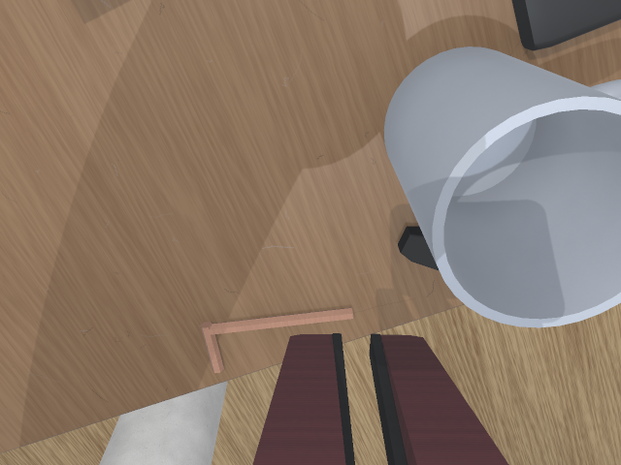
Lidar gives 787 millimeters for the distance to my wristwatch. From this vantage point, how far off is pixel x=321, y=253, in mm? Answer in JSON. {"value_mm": 251}
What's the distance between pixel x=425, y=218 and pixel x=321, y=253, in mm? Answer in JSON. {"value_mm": 108}
